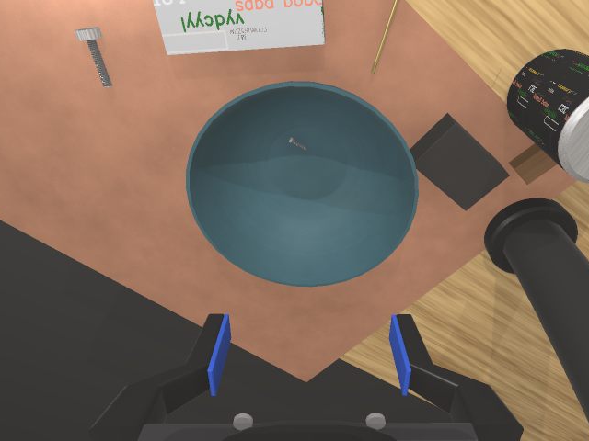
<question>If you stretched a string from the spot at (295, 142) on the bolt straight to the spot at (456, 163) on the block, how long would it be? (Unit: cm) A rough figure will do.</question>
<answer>15 cm</answer>
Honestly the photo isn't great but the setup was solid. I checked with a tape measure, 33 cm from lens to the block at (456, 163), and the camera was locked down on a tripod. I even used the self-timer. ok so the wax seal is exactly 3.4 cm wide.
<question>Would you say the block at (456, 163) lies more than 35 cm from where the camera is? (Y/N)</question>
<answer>N</answer>
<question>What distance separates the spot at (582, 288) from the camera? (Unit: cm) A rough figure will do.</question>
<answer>28 cm</answer>
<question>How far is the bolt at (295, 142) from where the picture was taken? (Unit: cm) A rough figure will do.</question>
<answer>36 cm</answer>
